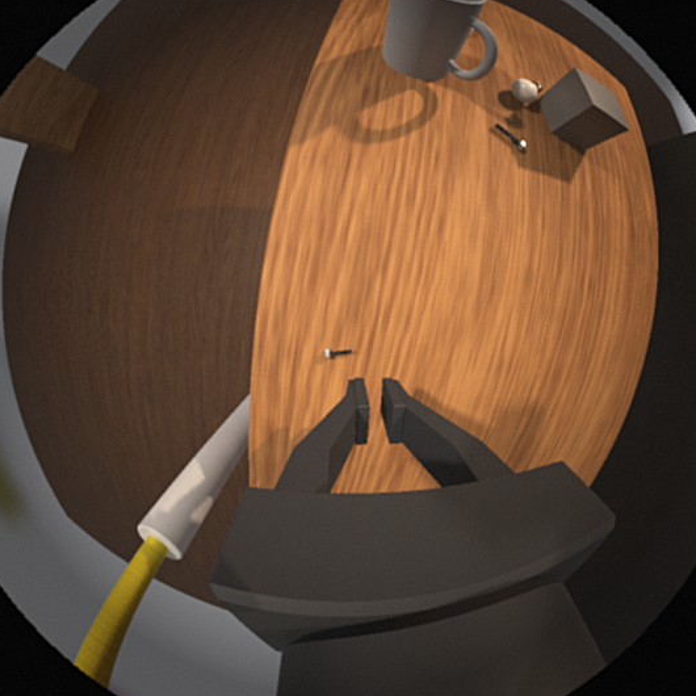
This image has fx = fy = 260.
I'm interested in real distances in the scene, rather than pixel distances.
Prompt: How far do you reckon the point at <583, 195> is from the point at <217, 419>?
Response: 1.51 metres

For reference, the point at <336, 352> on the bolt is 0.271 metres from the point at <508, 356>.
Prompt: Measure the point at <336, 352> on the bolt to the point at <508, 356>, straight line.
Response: 0.271 metres

